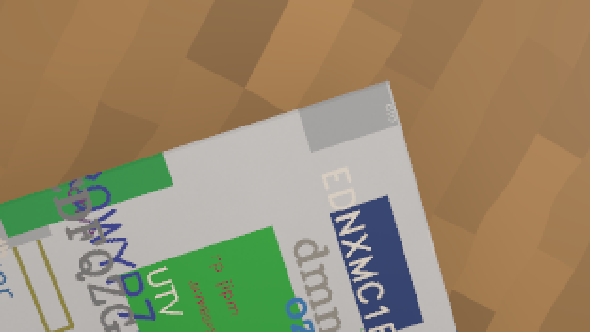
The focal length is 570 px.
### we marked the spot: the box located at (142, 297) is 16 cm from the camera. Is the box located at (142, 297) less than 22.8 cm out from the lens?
yes

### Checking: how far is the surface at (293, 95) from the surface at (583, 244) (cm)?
about 12.3 cm

